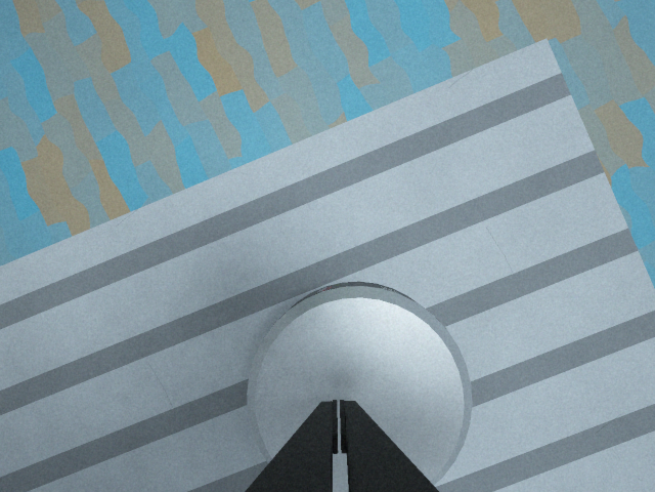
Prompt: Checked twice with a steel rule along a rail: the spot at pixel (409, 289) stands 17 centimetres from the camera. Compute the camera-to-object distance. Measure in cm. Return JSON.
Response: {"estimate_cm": 17}

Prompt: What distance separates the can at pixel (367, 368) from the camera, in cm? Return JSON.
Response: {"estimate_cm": 14}

